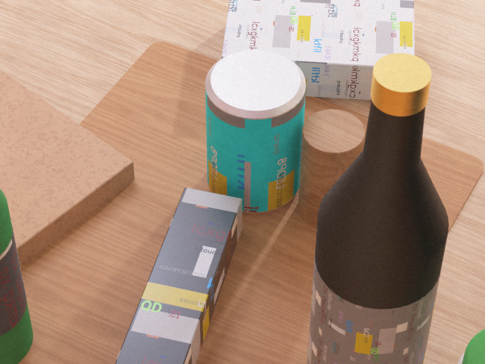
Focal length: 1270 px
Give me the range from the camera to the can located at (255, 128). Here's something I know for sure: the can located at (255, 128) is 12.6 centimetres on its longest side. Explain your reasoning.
Physical size ≈ 12.6 cm (given)
Opposite edges: (255, 49), (255, 212)
Size in pixels = 212 - 49 = 163 px
Depth = focal length · physical size / size in pixels = 1270 · 12.6 / 163 = 98.2 cm
